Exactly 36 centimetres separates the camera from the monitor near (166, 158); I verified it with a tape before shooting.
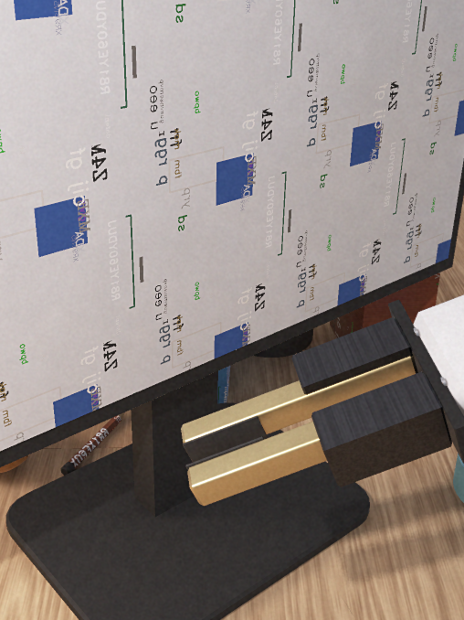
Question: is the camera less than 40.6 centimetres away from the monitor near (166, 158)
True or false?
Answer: true

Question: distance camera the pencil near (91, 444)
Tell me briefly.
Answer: The depth of the pencil near (91, 444) is 52.1 centimetres.

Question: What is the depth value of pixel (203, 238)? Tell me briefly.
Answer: Pixel (203, 238) sits 39.3 centimetres from the camera.

